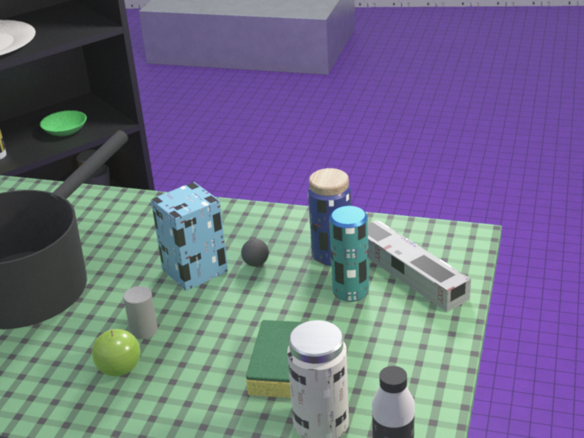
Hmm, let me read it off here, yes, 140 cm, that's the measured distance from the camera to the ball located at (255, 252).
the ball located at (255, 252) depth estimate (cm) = 140
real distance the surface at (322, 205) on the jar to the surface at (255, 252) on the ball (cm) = 13.1
